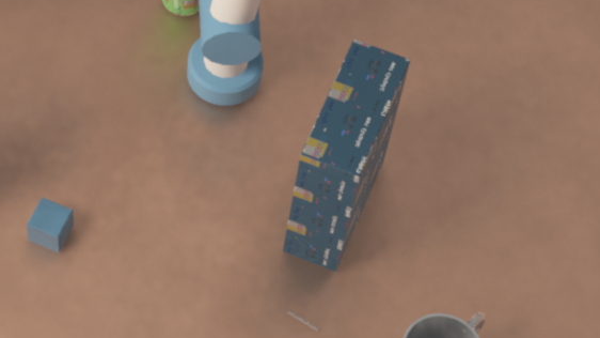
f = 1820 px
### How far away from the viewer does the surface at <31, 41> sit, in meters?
It's about 2.17 m away.

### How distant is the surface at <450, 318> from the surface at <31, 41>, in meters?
Roughly 0.61 m in a straight line.

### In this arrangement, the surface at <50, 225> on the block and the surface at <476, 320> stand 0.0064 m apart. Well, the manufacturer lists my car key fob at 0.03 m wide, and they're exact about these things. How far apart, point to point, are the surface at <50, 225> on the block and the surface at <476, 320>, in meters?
It looks closer to 0.48 m, so I'd double-check that 0.0064 m.

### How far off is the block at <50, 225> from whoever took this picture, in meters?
Looks like 2 m.

